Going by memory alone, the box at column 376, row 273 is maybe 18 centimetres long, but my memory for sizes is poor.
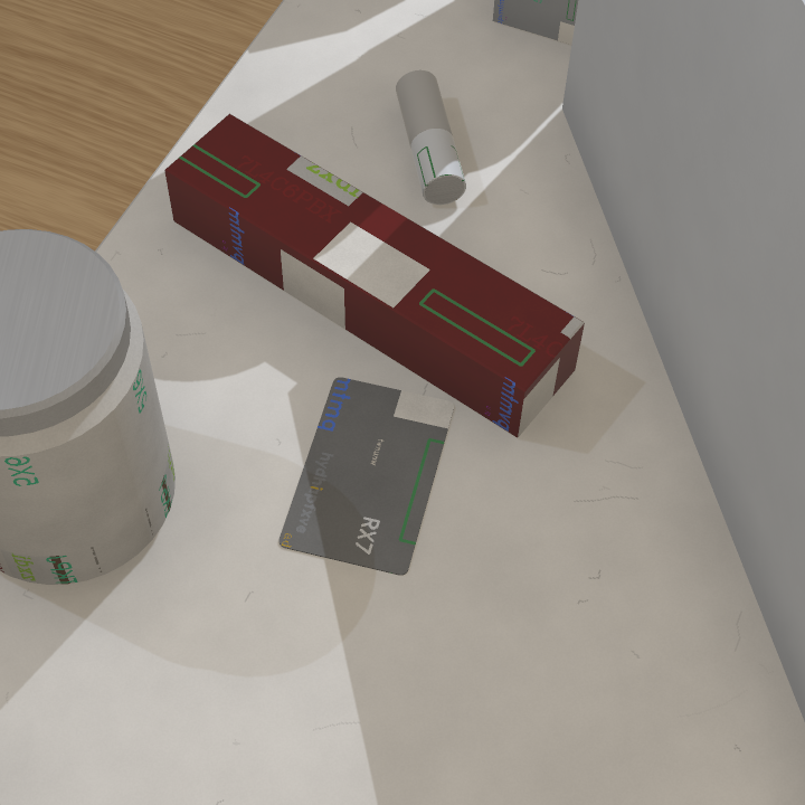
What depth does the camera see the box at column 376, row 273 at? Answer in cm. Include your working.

Real span ≈ 19.9 cm
Edges: (187, 151), (561, 386)
Span in pixels = √((561 - 187)² + (386 - 151)²) = 442 px
Focal length ≈ 1430 px
Depth = focal length · real span / span in pixels = 1430 · 19.9 / 442 = 64.4 cm
